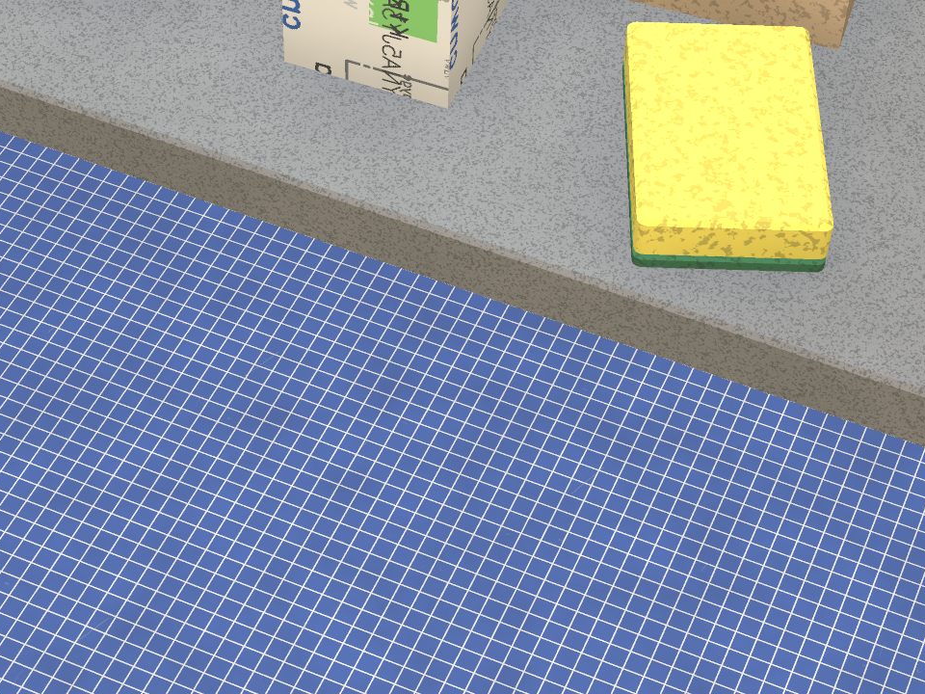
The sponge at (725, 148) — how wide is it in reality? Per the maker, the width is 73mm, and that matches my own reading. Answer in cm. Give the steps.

Physical span = 7.3 cm (given)
Answer: 7.3 cm
